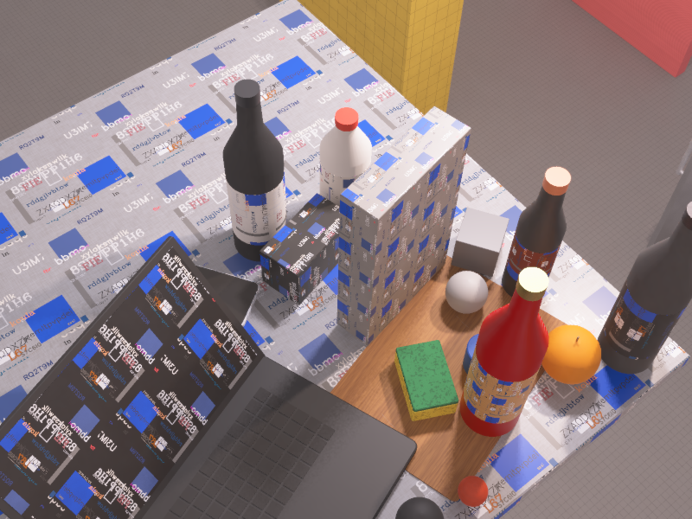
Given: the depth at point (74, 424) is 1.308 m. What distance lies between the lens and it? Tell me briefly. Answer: Depth: 1.308 m.
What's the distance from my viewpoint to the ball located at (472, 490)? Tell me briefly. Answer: It's 1.399 m away.
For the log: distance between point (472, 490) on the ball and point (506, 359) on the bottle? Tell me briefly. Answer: I get 0.233 m.
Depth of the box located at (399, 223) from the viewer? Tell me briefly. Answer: The camera is 1.364 m from the box located at (399, 223).
